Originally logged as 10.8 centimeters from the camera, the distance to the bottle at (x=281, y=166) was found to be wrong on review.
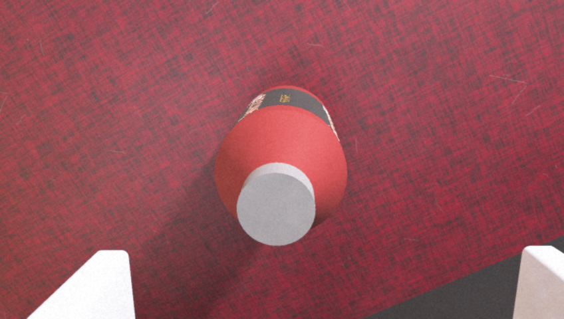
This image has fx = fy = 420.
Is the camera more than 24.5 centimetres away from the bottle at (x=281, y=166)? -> No
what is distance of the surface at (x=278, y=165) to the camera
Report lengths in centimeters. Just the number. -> 16.5
